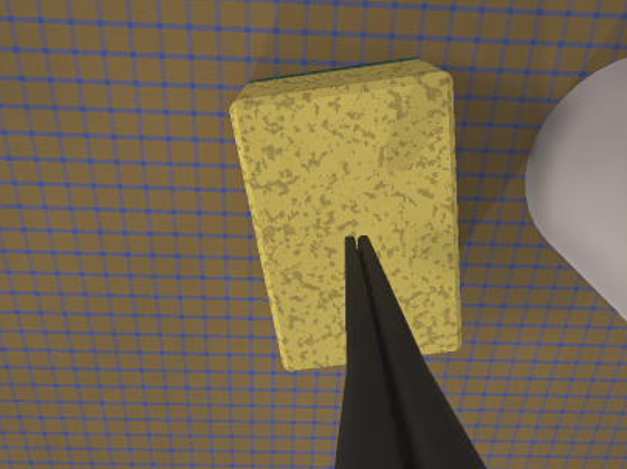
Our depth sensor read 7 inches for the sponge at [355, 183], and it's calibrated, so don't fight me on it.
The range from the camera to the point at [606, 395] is 12 inches.
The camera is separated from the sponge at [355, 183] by 7 inches.
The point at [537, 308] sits 11 inches from the camera.
